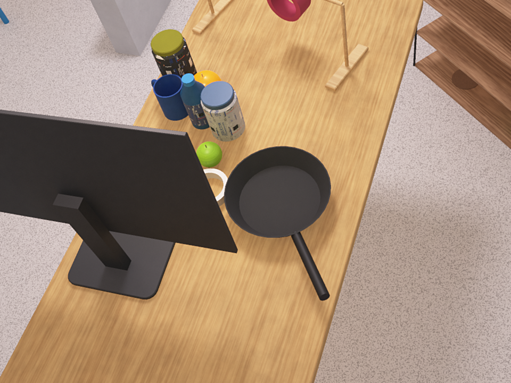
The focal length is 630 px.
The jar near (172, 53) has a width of 8.6 centimeters.
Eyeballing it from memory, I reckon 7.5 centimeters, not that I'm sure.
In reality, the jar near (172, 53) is 8.6 centimeters wide.
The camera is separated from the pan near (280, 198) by 144 centimeters.
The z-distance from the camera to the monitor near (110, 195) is 115.1 centimeters.
